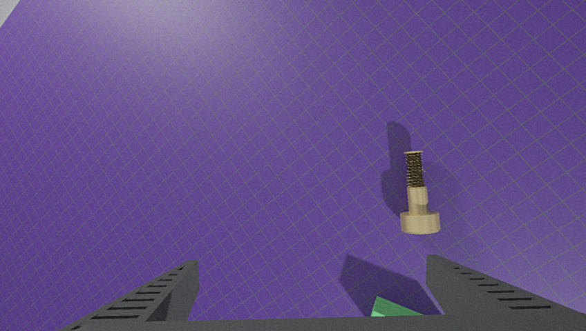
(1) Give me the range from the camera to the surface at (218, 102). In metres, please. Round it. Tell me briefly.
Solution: Approximately 0.45 m.
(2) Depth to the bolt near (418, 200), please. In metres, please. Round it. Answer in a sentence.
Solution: The camera is 0.34 m from the bolt near (418, 200).
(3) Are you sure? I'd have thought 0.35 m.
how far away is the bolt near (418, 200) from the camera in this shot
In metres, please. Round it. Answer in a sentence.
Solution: I'd estimate 0.34 m.
